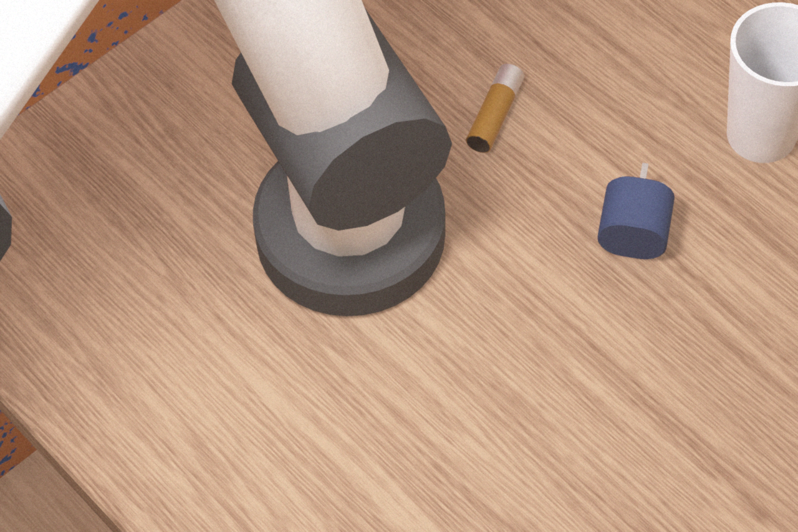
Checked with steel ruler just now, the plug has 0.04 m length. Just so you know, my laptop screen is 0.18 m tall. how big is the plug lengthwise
I'll go with the given 0.04 m.
